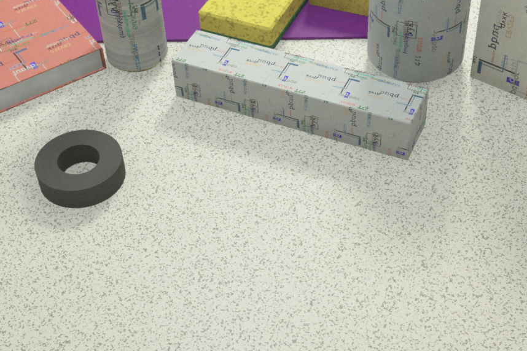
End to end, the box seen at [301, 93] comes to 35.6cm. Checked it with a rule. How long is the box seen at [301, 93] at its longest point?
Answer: 35.6cm
